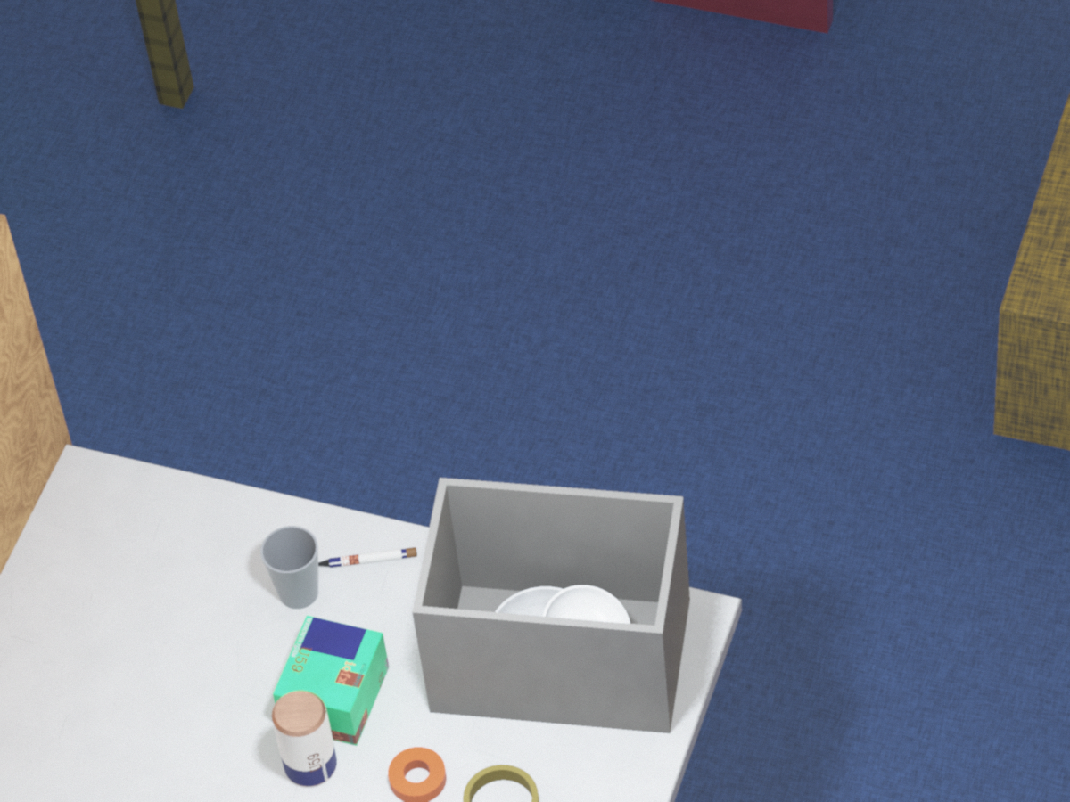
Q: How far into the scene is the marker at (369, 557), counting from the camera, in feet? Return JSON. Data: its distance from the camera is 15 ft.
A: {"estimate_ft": 15}
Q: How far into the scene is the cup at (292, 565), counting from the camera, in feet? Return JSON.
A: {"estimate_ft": 14.9}
